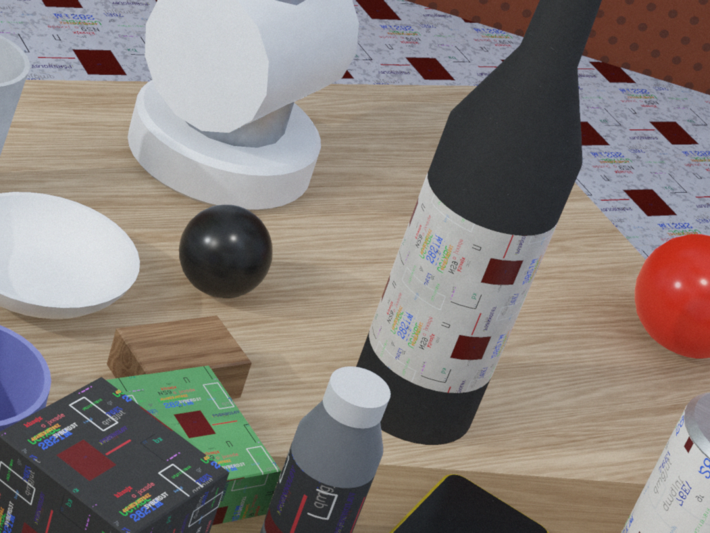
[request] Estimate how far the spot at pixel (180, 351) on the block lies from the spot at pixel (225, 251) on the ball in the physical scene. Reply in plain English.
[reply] Straight-line distance, the spot at pixel (225, 251) on the ball to the spot at pixel (180, 351) on the block: 86 mm.
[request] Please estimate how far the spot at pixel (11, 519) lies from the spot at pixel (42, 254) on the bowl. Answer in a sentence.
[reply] A straight line from the spot at pixel (42, 254) on the bowl to the spot at pixel (11, 519) would be 330 mm long.
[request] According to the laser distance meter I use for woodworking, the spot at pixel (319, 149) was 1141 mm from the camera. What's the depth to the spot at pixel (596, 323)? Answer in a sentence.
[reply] The spot at pixel (596, 323) has a depth from the camera of 1124 mm.
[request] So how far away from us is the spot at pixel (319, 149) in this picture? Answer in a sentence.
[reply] The distance between the lens and the spot at pixel (319, 149) is 1141 mm.
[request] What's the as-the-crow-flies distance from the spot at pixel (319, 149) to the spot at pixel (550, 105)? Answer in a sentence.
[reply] A string stretched from the spot at pixel (319, 149) to the spot at pixel (550, 105) would measure 310 mm.
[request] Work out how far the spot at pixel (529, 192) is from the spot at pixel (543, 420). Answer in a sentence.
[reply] Measured point to point, the spot at pixel (529, 192) and the spot at pixel (543, 420) are 200 mm apart.
